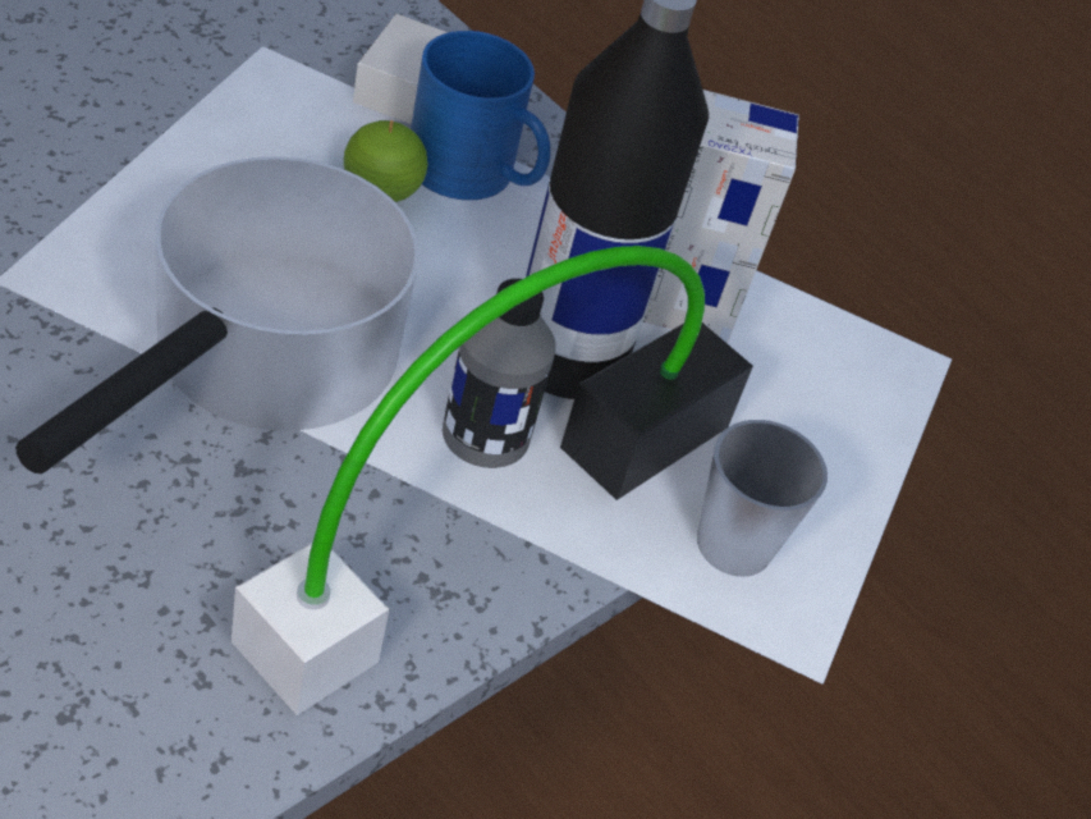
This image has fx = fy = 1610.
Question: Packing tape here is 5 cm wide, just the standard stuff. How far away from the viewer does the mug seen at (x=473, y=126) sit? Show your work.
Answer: Physical size ~ 9.4 cm
Edge pixels: (410, 127), (527, 103)
Size in the image = sqrt((527 - 410)**2 + (127 - 103)**2) = 119 px
Distance from the camera = focal length * physical size / size in the image = 1610 * 9.4 / 119 = 127.2 cm
